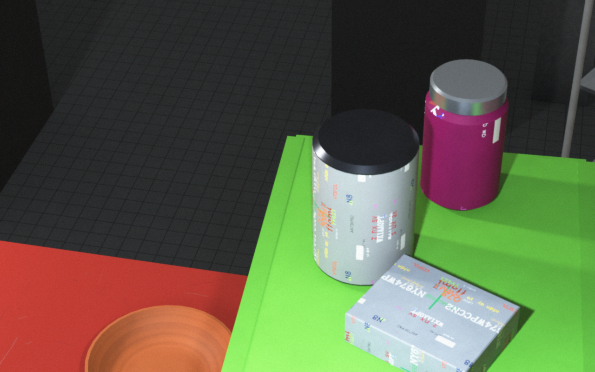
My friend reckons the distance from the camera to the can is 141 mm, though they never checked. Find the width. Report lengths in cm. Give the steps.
Depth ≈ 85.4 cm
Edges: (312, 197), (416, 197)
Size in the image = 416 − 312 = 104 px
Focal length ≈ 1220 px
Actual size = depth × size in the image / focal length = 85.4 × 104 / 1220 = 7.3 cm
